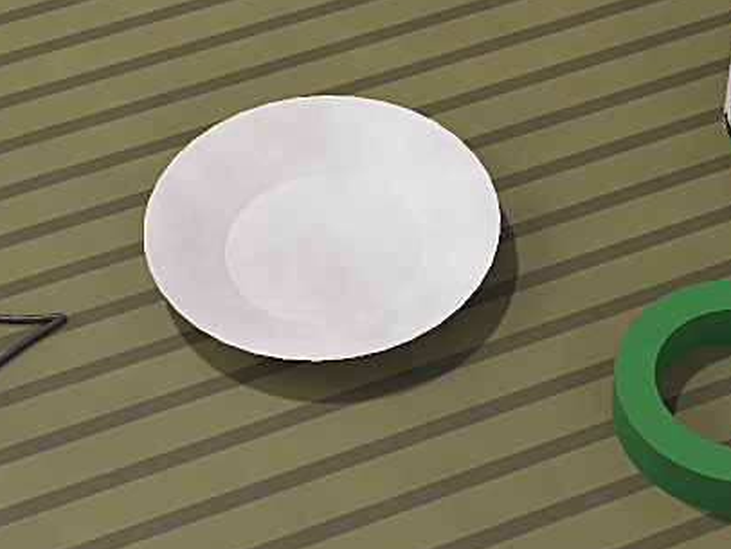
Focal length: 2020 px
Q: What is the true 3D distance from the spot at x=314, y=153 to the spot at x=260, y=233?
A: As the crow flies, the spot at x=314, y=153 to the spot at x=260, y=233 is 5.3 cm.
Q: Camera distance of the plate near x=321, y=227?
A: The distance from the camera to the plate near x=321, y=227 is 95.7 cm.
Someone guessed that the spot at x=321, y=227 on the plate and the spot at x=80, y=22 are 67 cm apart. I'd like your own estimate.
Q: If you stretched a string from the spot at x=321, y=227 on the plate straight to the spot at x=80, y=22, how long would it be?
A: The vector from the spot at x=321, y=227 on the plate to the spot at x=80, y=22 has a length of 19.9 cm.
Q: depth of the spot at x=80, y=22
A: The spot at x=80, y=22 has a depth from the camera of 106.3 cm.
